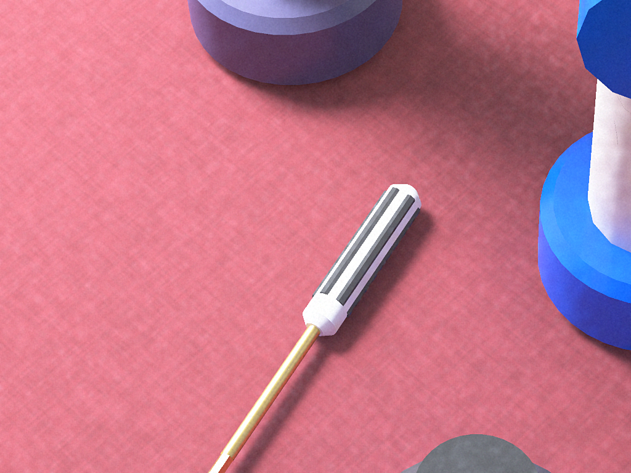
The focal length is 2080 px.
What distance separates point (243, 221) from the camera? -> Approx. 69.3 cm
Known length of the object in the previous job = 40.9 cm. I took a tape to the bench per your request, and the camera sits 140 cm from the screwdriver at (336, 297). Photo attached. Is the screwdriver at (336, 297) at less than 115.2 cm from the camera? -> No
